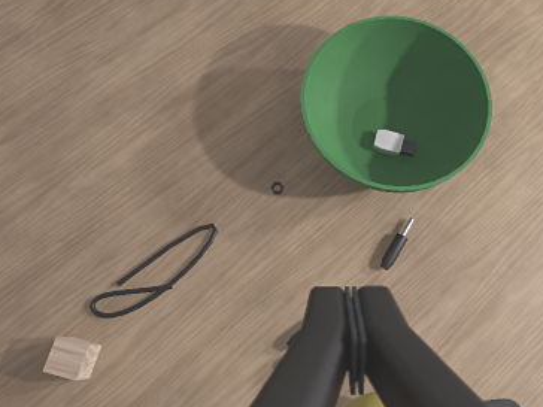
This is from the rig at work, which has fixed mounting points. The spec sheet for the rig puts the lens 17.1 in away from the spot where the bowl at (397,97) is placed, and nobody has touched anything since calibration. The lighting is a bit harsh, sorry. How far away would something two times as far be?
34.2 in
